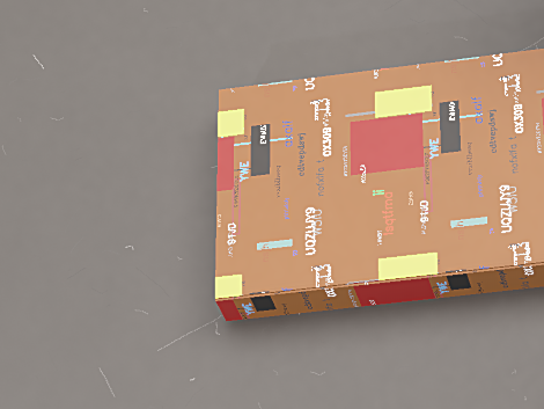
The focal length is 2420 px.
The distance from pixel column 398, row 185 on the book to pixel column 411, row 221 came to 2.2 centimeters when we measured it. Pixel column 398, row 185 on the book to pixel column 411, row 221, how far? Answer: The distance from pixel column 398, row 185 on the book to pixel column 411, row 221 is 2.2 centimeters.
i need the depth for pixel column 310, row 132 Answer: Pixel column 310, row 132 has a depth from the camera of 121.6 centimeters.
